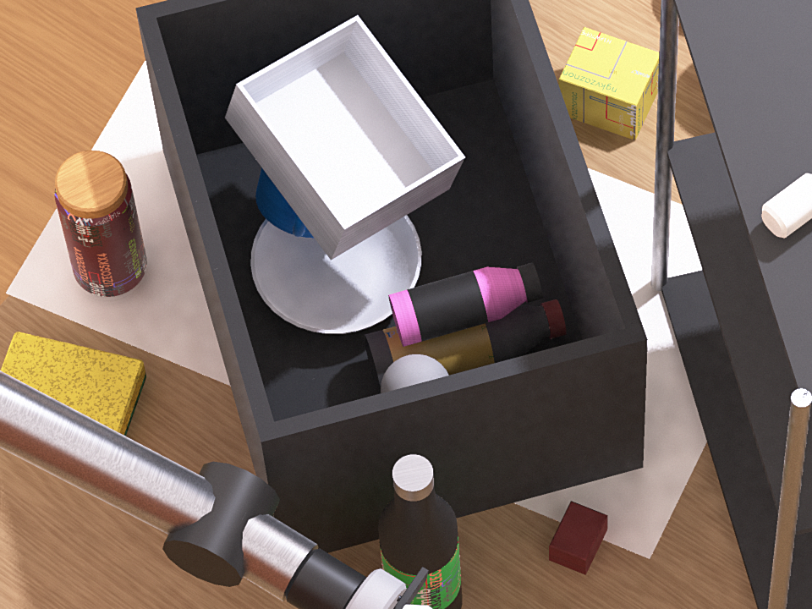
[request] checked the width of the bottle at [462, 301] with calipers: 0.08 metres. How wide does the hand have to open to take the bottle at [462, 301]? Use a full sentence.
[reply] Edge to edge, the bottle at [462, 301] spans 0.08 metres.
